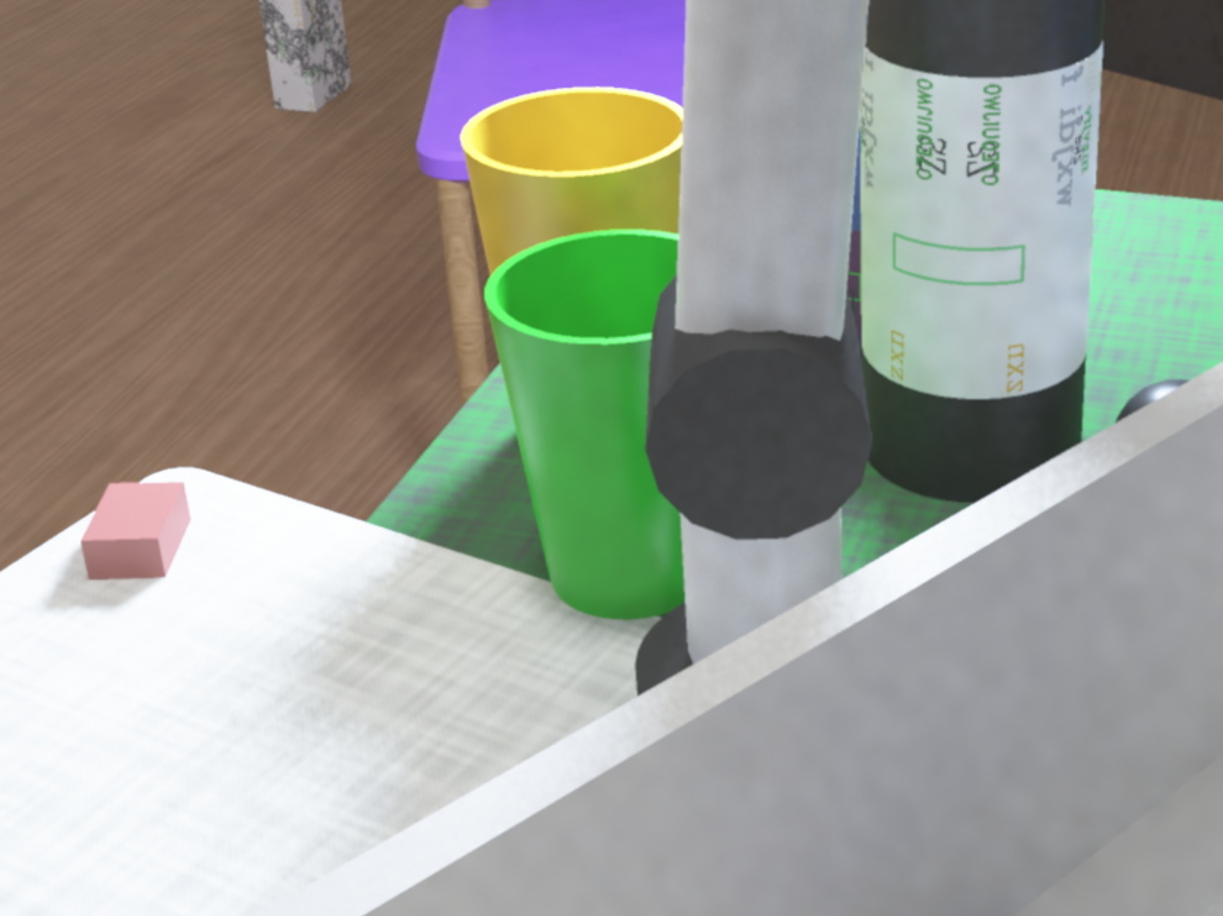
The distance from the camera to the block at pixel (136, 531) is 0.636m.
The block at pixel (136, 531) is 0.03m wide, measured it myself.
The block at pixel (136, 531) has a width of 0.03m.
